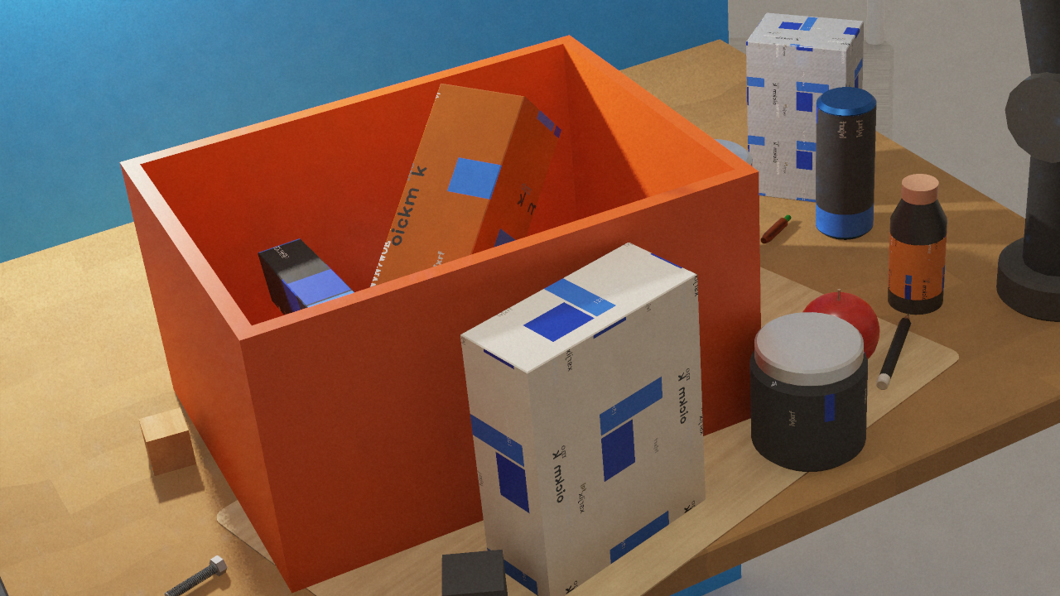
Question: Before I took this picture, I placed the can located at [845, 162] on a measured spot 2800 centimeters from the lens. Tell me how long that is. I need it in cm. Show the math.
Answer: 2800 centimeters can't be right, so I'll go by the picture.
Distance from the camera ≈ 157.9 cm
Edges: (845, 87), (845, 239)
Span in pixels = 239 - 87 = 152 px
Focal length ≈ 1740 px
Physical span = distance from the camera * span in pixels / focal length = 157.9 * 152 / 1740 = 13.8 cm
